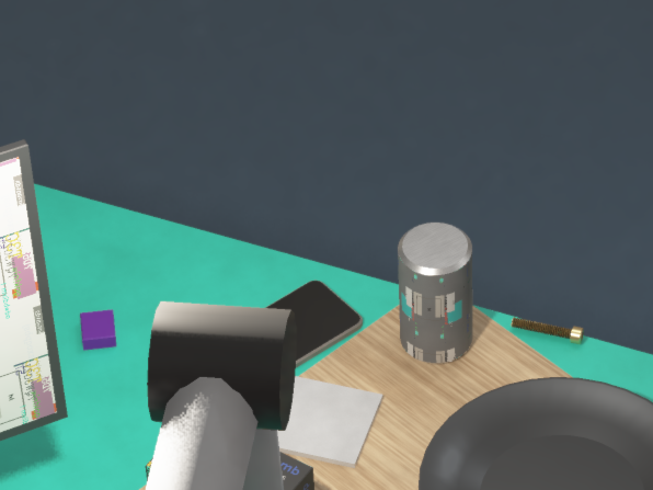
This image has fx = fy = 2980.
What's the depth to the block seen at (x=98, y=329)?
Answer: 2.72 meters
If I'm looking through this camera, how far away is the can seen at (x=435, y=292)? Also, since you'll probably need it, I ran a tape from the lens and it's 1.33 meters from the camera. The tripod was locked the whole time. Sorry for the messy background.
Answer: 1.33 meters
